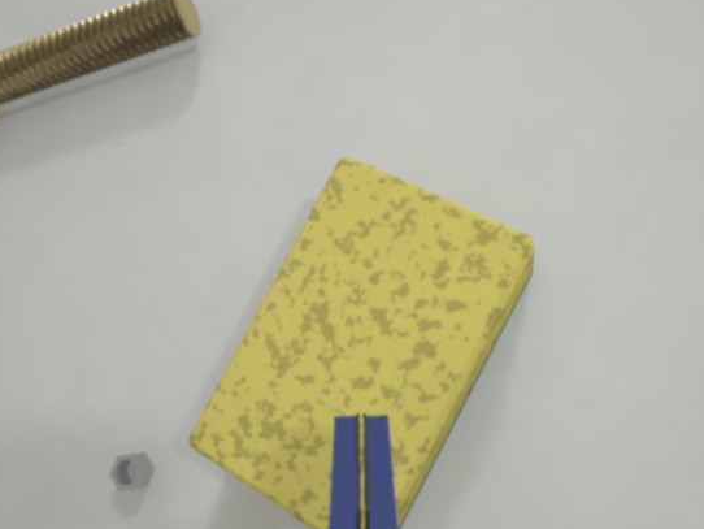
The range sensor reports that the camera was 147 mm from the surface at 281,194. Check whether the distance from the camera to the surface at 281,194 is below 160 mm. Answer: yes
